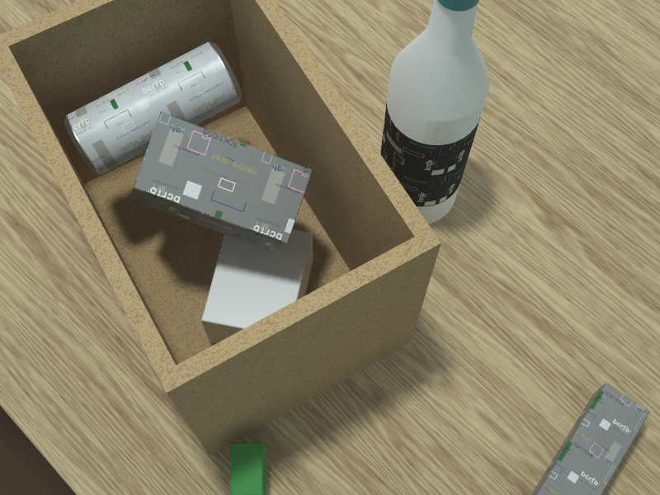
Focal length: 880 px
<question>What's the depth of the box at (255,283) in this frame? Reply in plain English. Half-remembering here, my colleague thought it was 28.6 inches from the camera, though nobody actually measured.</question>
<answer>28.8 inches.</answer>
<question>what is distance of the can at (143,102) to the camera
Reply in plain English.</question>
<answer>26.6 inches.</answer>
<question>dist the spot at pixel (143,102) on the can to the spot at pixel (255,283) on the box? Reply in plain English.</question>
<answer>Looks like 6.8 inches.</answer>
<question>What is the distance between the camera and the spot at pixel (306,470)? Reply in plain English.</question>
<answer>I'd estimate 28.9 inches.</answer>
